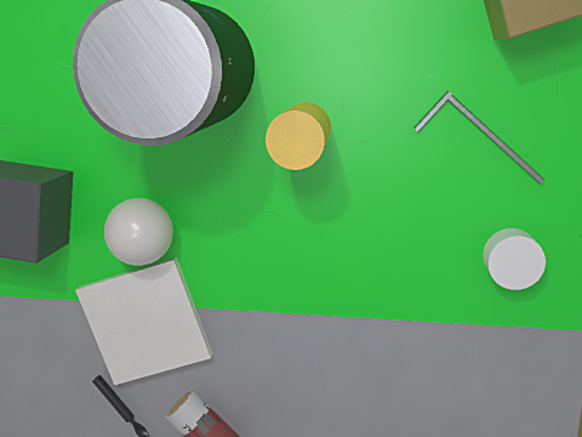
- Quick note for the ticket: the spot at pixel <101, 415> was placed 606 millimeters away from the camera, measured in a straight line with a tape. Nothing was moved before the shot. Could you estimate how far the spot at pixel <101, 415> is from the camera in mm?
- 606 millimeters
